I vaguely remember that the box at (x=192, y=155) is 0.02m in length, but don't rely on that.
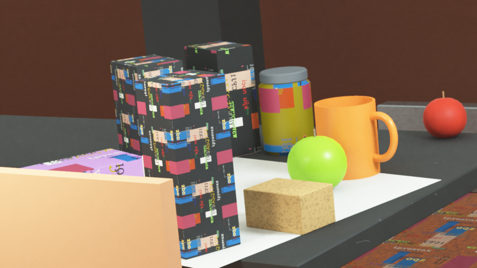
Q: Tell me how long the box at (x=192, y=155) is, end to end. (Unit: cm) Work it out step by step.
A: Distance from the camera: about 152.5 cm
Edges: (179, 71), (198, 256)
Apparent size = sqrt((198 - 179)^2 + (256 - 71)^2) = 186 px
Focal length: about 1380 px
True size = distance from the camera * apparent size / focal length = 152.5 * 186 / 1380 = 20.6 cm
